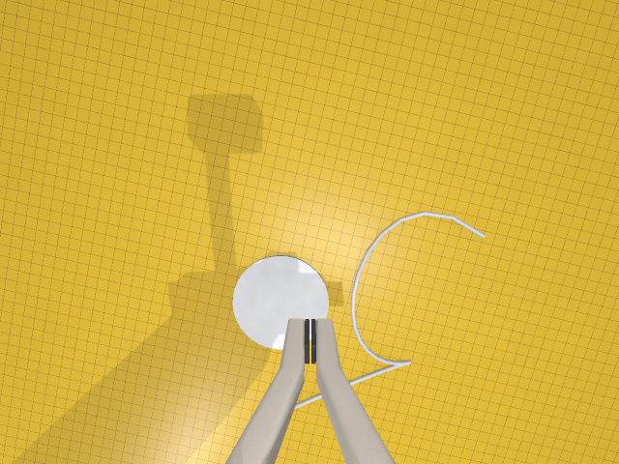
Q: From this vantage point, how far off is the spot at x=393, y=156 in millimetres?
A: approximately 233 millimetres
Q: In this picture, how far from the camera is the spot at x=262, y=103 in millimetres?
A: approximately 229 millimetres
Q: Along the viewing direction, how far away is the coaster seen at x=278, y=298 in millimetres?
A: approximately 241 millimetres
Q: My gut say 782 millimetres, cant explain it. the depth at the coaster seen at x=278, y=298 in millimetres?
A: approximately 241 millimetres
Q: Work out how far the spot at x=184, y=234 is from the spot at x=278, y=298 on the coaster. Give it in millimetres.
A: approximately 110 millimetres
